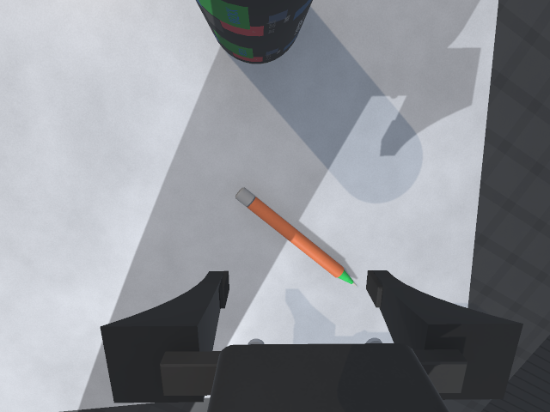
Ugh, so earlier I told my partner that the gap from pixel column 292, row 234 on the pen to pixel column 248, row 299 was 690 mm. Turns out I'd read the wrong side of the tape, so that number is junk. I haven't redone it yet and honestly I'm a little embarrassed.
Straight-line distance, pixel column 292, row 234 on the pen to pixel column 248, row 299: 62 mm.
